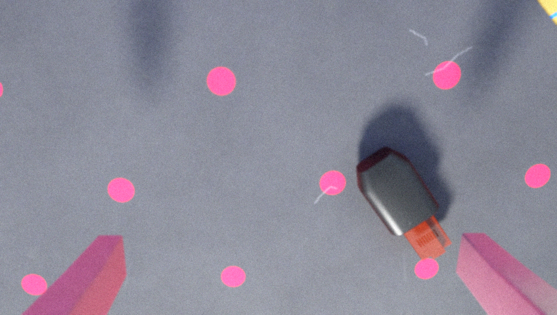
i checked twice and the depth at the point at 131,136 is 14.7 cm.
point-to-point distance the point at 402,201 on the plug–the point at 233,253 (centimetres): 6.3
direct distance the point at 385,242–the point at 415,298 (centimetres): 2.8
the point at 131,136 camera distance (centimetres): 14.7
